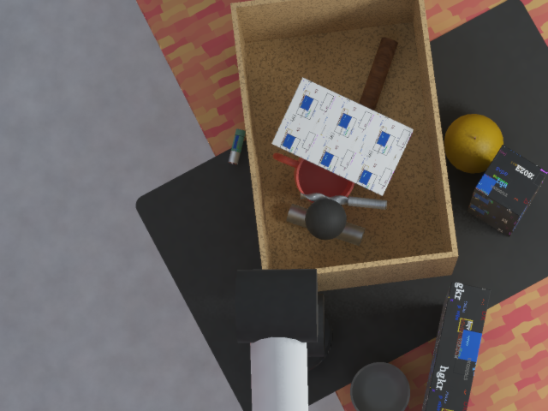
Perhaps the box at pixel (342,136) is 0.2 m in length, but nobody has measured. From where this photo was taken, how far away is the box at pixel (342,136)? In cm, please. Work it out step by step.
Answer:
Real span ≈ 16.6 cm
Opposite edges: (287, 110), (397, 162)
Span in the image = √((397 − 287)² + (162 − 110)²) = 122 px
Focal length ≈ 2100 px
Distance = focal length × real span ÷ span in the image = 2100 × 16.6 ÷ 122 = 285.7 cm
